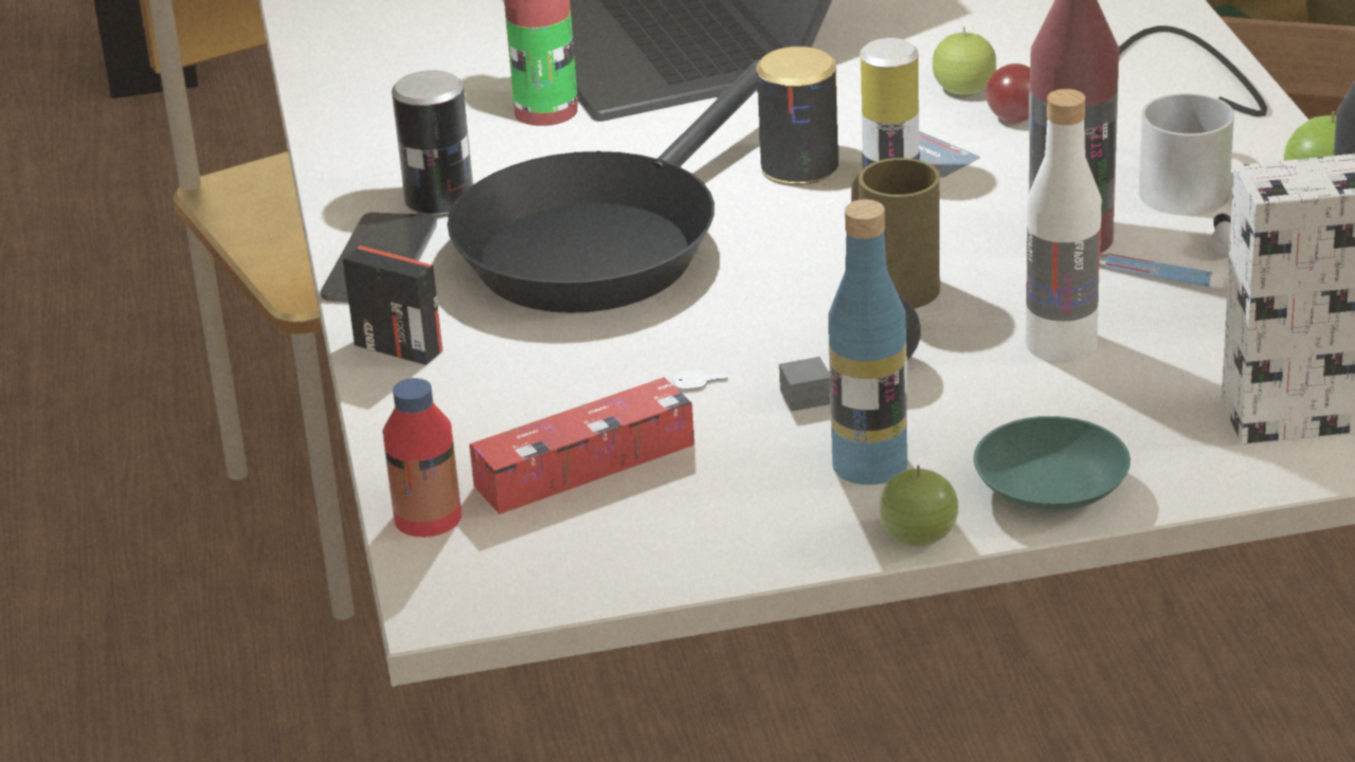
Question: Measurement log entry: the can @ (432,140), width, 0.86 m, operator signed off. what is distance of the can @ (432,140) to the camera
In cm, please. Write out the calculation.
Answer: 0.86 m can't be right, so I'll go by the picture.
Real span ≈ 6.4 cm
Edge pixels: (398, 146), (467, 139)
Apparent span = sqrt((467 - 398)^2 + (146 - 139)^2) = 69 px
Focal length ≈ 2880 px
Depth = focal length * real span / apparent span = 2880 * 6.4 / 69 = 267.1 cm
